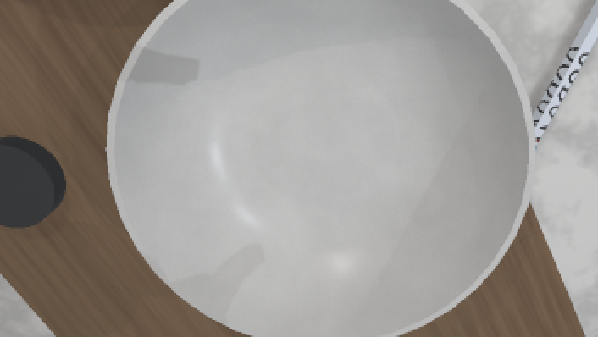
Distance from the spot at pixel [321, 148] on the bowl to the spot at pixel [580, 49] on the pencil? The distance is about 12.7 cm.
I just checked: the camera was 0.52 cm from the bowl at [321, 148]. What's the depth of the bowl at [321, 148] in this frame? 0.52 cm can't be right. It looks like about 26.7 cm.
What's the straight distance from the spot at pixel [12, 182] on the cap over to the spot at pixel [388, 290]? 19 cm
